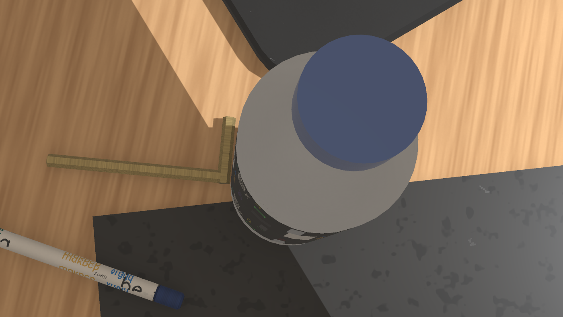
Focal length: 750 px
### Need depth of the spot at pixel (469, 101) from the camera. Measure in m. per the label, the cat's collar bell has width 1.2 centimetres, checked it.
0.358 m

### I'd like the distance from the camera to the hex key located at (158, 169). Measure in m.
0.335 m

